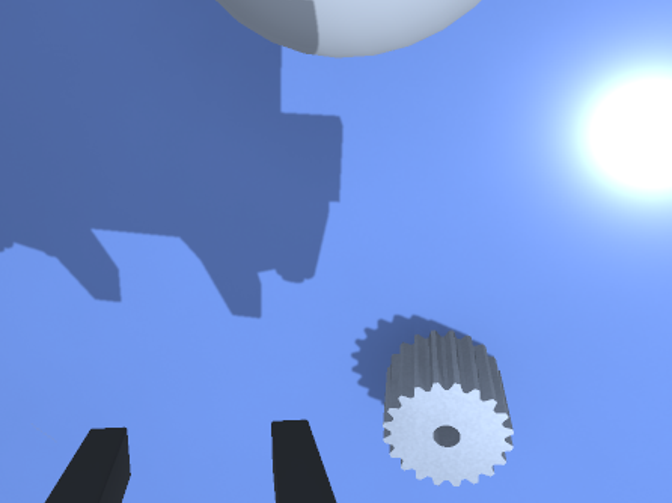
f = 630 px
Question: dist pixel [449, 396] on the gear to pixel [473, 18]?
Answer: 7.4cm.

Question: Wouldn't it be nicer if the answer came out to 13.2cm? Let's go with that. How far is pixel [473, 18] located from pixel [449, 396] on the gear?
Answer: 7.4cm.

